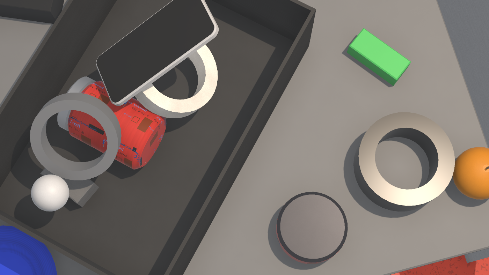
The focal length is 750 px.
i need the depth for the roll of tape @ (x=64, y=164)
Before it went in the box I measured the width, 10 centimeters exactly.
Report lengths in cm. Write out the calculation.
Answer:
Actual size ≈ 10.0 cm (as stated)
Edges: (36, 116), (115, 156)
Apparent size = √((115 - 36)² + (156 - 116)²) = 89 px
Depth = focal length × actual size / apparent size = 750 × 10.0 / 89 = 84.3 cm
